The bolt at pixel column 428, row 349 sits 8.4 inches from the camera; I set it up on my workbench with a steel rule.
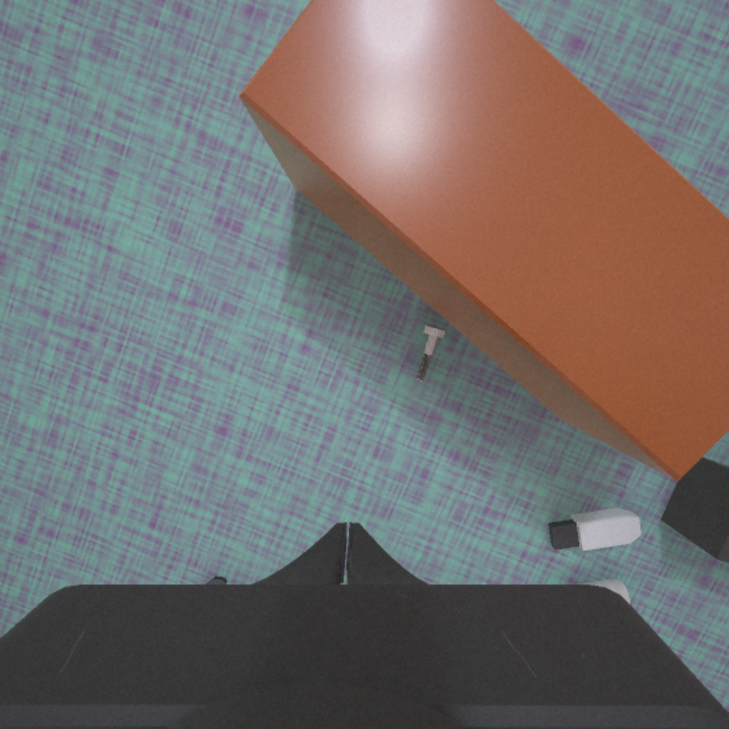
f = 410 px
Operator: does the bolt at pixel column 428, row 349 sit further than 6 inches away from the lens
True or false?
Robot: True.
